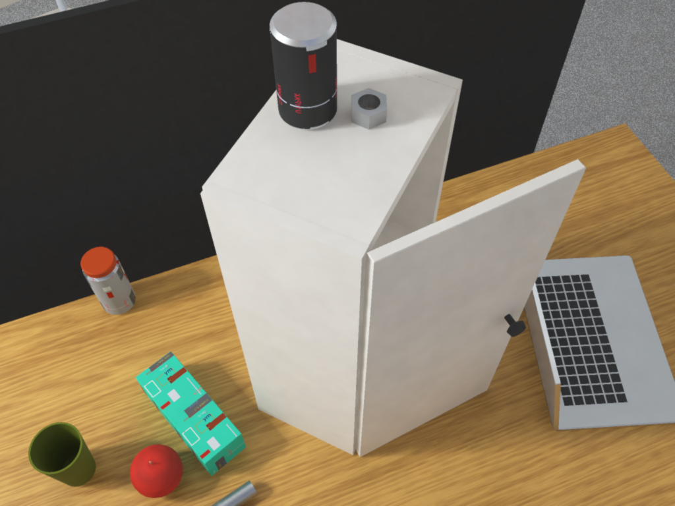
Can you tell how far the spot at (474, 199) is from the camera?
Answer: Roughly 58.5 inches.
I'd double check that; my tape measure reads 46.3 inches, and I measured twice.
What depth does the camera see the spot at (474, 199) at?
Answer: 46.3 inches.
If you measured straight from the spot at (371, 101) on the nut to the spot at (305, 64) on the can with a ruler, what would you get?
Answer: Roughly 3.6 inches.
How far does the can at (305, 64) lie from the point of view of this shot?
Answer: Roughly 21.5 inches.
